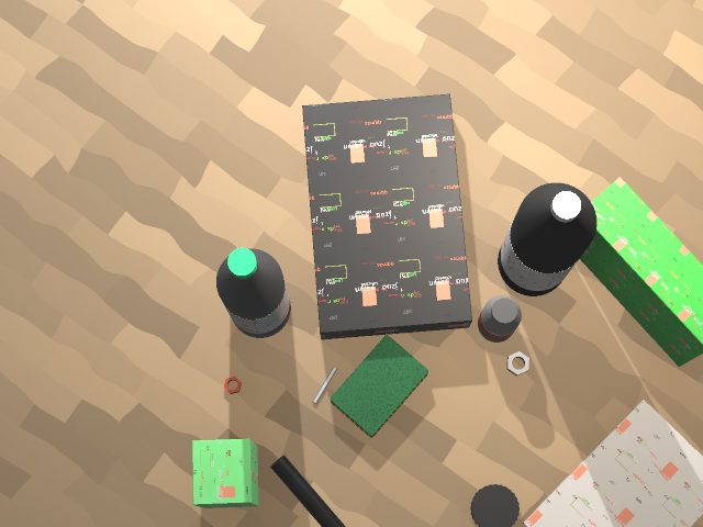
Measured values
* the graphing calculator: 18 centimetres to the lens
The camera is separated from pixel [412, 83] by 191 centimetres.
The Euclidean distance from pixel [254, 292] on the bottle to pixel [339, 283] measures 20 centimetres.
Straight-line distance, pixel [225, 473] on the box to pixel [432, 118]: 51 centimetres.
